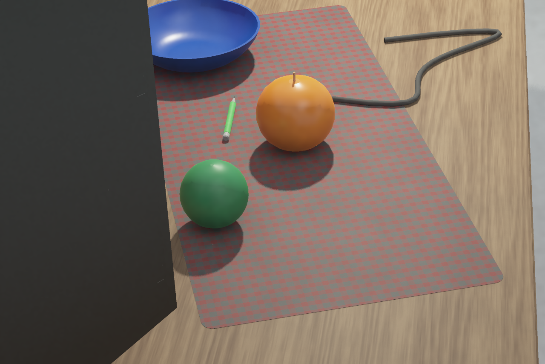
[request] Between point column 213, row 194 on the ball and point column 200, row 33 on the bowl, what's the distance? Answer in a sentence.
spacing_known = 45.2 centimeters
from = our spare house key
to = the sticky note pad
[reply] The straight-line distance between point column 213, row 194 on the ball and point column 200, row 33 on the bowl is 42.3 centimeters.
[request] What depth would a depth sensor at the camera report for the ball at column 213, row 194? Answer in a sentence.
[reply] The camera is separated from the ball at column 213, row 194 by 123.4 centimeters.
